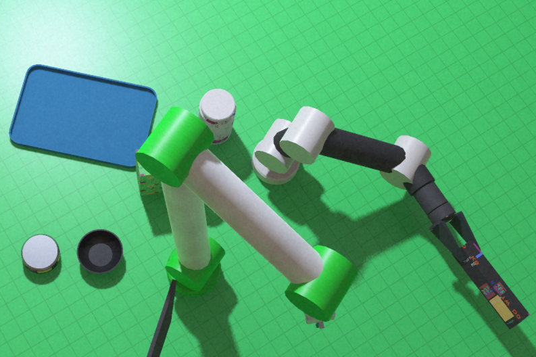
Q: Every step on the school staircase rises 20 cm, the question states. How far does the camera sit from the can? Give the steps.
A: Physical size ~ 8.5 cm
Edges: (21, 253), (59, 253)
Size in pixels = 59 - 21 = 38 px
Focal length ~ 1030 px
Depth = focal length * physical size / size in pixels = 1030 * 8.5 / 38 = 230.4 cm
